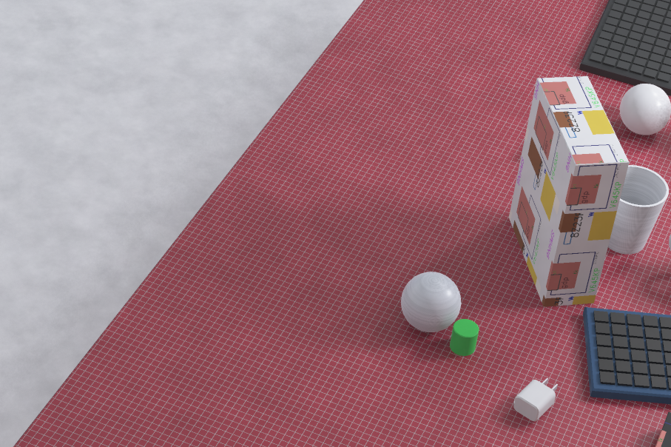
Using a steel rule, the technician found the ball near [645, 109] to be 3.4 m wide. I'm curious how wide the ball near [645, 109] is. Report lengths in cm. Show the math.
3.4 m can't be right, so I'll go by the picture.
Depth ≈ 230.4 cm
Edge pixels: (627, 91), (663, 126)
Span in the image = √((663 - 627)² + (126 - 91)²) = 50 px
Focal length ≈ 1790 px
Physical span = depth · span in the image / focal length = 230.4 · 50 / 1790 = 6.4 cm
